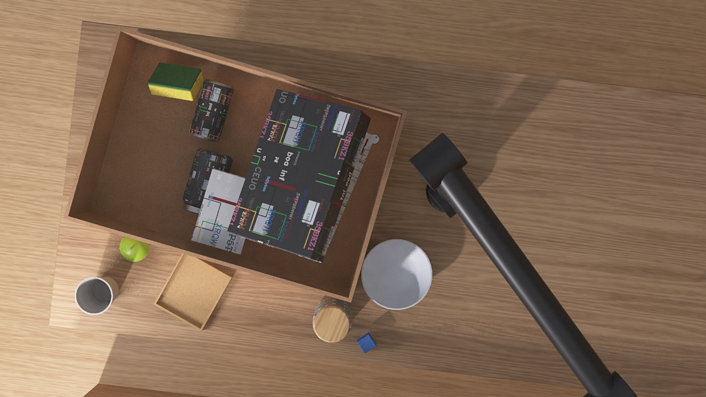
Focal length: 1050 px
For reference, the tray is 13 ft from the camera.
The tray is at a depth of 13 ft.
